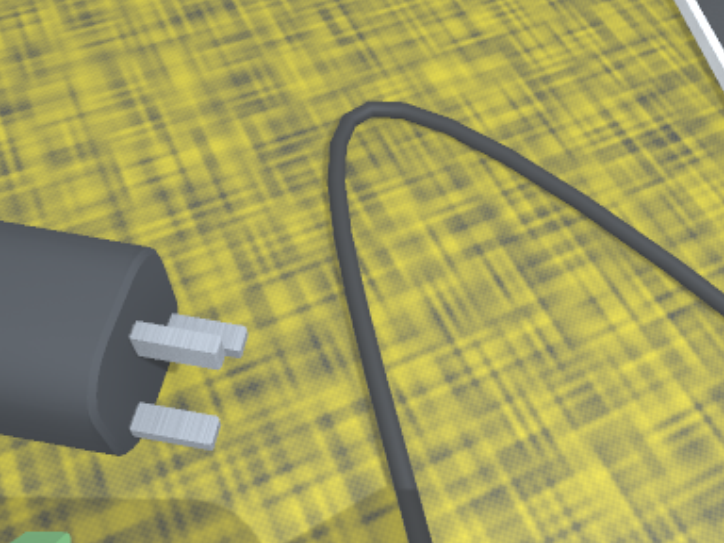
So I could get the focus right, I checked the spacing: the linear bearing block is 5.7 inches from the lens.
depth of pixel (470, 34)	10 inches
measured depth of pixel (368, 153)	9 inches
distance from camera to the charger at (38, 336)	5.9 inches
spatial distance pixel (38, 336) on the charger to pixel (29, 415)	0.7 inches
